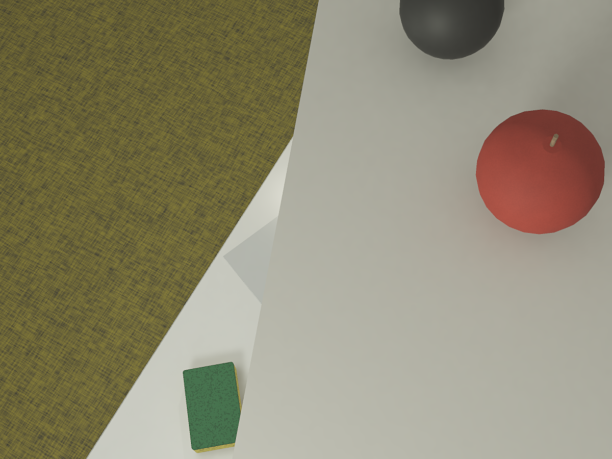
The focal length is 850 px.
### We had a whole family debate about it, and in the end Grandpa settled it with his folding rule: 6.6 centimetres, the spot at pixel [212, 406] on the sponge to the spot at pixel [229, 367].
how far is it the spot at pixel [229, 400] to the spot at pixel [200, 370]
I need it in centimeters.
6.9 centimetres

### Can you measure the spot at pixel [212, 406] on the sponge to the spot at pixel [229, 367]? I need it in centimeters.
6.6 centimetres

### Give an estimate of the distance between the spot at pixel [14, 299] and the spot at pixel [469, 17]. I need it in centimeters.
188 centimetres

